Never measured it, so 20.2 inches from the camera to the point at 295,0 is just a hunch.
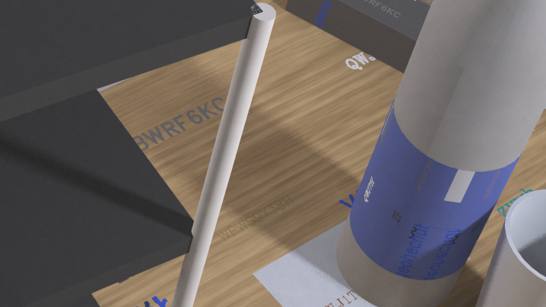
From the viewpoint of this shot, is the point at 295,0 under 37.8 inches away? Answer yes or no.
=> no
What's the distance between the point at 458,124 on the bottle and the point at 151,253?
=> 11.4 inches
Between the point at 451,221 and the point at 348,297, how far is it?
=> 4.4 inches
